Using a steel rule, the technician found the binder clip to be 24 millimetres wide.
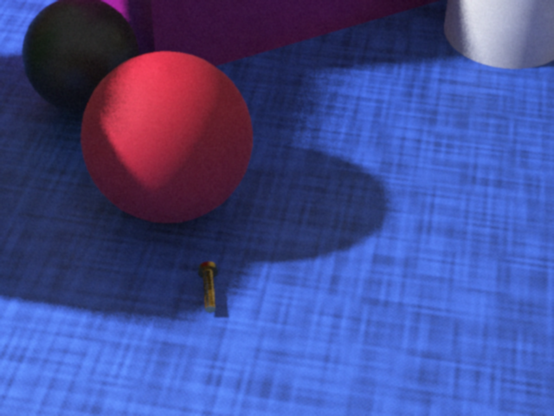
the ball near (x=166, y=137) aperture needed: 65 millimetres
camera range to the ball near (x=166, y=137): 394 millimetres
